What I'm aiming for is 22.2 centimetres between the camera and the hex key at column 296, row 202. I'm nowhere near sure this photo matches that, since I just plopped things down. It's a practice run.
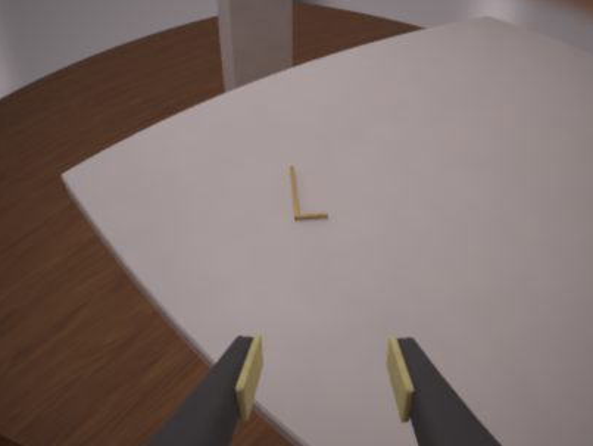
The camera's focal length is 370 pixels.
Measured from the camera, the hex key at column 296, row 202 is 31 centimetres away.
